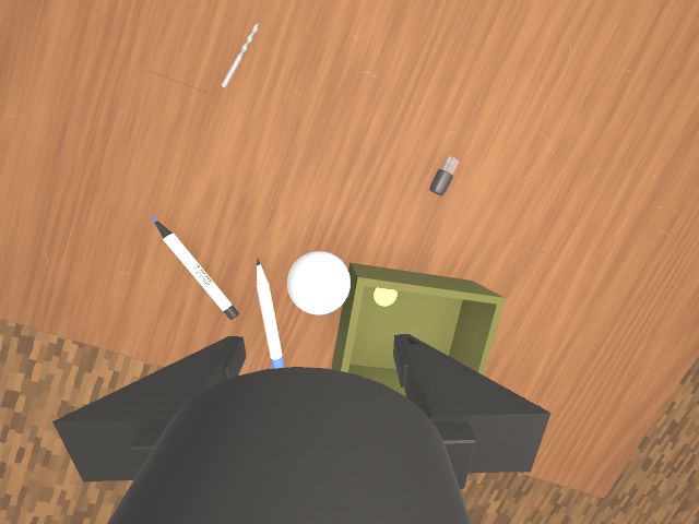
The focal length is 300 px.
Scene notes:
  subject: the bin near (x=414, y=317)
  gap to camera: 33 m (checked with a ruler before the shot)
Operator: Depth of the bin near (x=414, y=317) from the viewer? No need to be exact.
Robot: I think there's been a mix-up: it looks like 33 cm, not 33 m.
